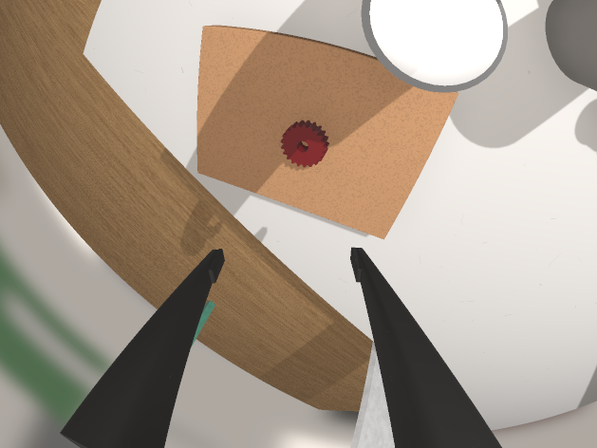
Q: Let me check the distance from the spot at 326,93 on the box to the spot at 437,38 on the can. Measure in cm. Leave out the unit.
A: 12.9
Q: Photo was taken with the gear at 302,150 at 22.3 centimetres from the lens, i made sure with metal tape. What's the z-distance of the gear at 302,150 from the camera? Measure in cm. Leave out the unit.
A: 22.3
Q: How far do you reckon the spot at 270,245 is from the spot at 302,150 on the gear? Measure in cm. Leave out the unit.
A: 17.4
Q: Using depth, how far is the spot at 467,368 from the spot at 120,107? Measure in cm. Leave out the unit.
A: 214.5
